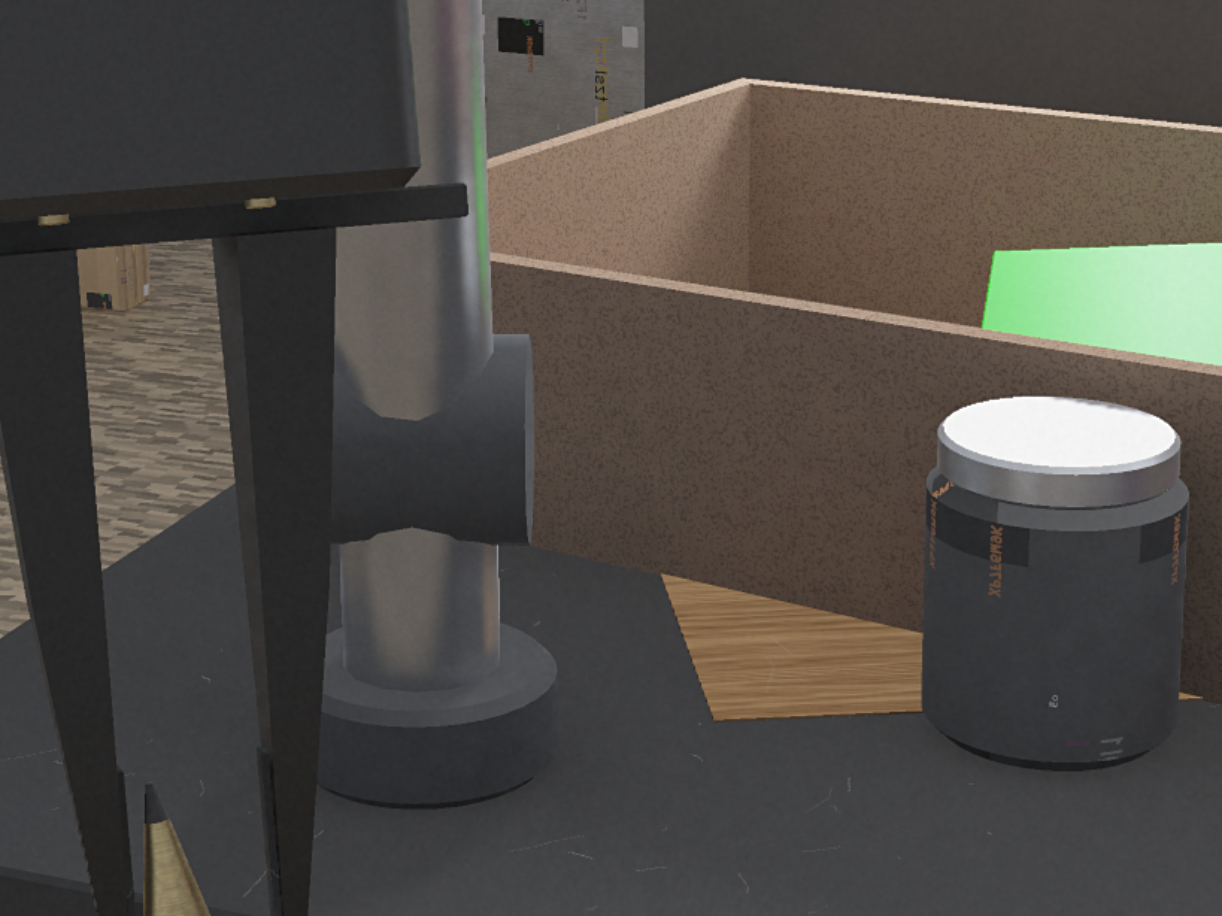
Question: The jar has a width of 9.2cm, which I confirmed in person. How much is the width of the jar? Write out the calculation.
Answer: Real size ≈ 9.2 cm (from the question)
So the width is 9.2 cm.
